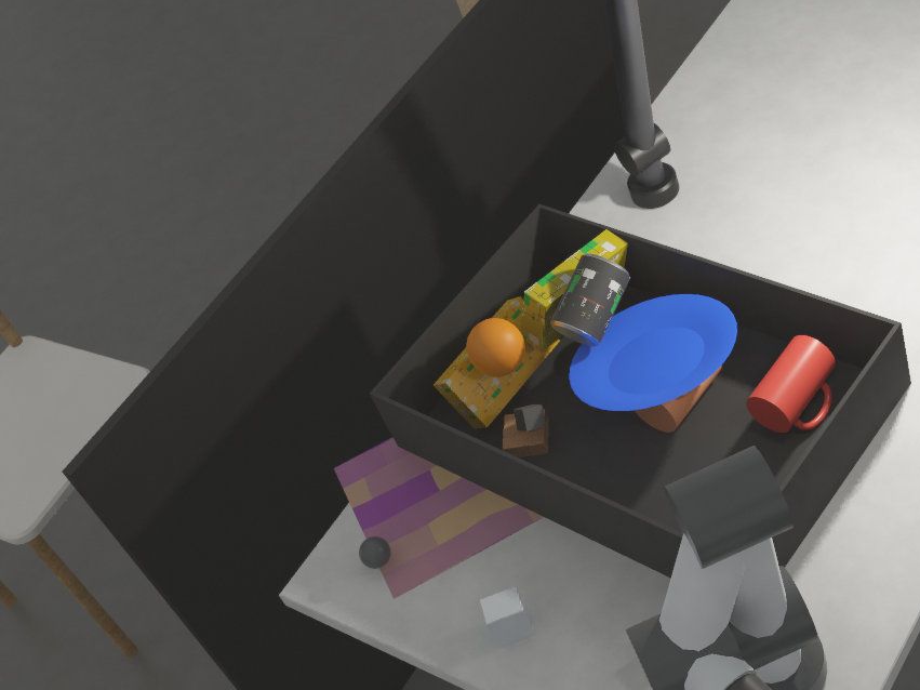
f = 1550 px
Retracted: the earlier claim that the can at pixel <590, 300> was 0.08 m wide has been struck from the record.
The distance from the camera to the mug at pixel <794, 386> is 1.98 m.
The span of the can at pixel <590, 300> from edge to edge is 0.07 m.
